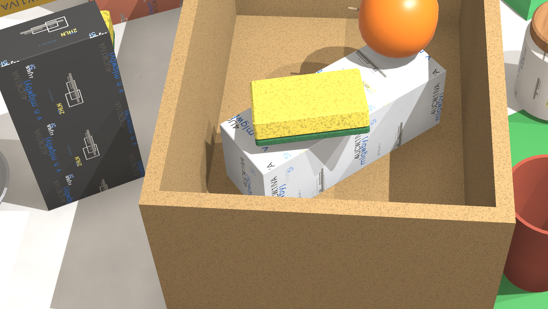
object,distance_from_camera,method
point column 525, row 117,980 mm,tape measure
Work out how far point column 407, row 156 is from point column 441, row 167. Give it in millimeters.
Roughly 36 mm.
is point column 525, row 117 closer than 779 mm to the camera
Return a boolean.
False
